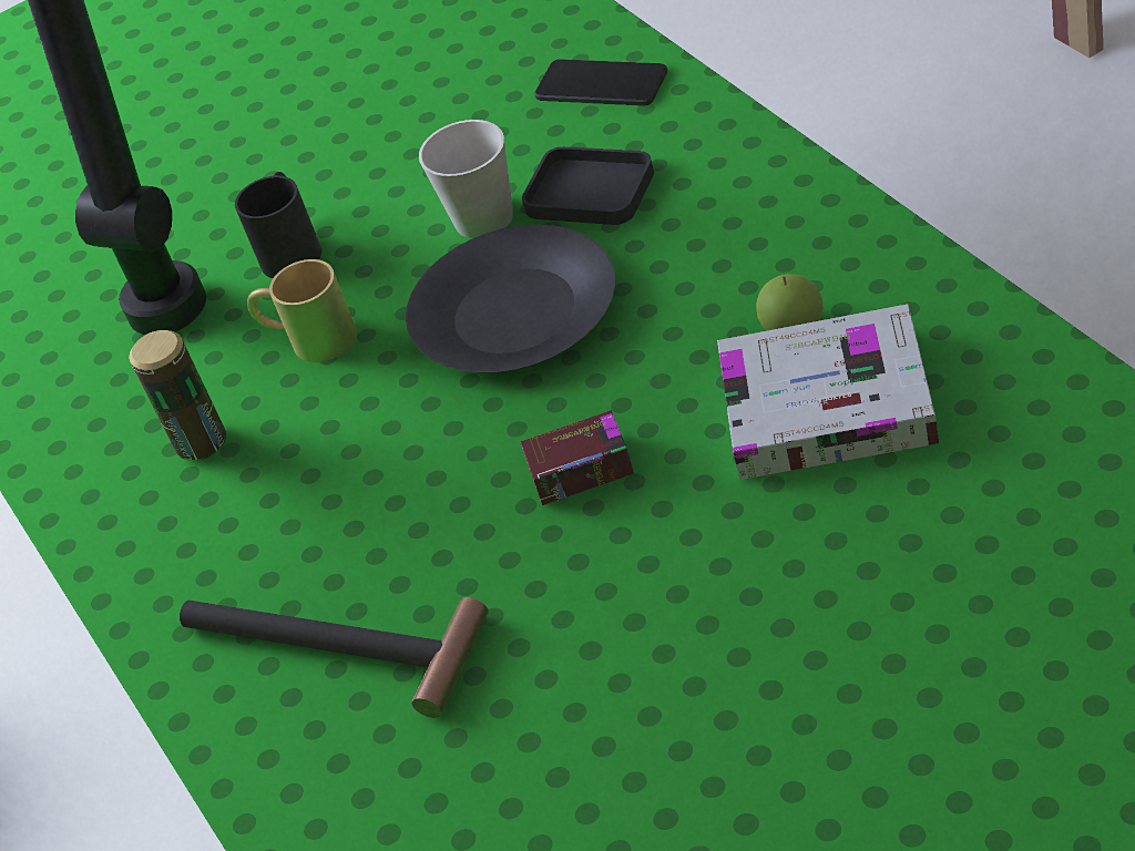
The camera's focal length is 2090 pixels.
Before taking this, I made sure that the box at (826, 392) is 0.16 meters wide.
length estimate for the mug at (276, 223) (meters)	0.09
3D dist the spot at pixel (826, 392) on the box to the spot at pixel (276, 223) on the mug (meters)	0.57
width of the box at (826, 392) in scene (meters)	0.16
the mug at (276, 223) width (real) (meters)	0.06
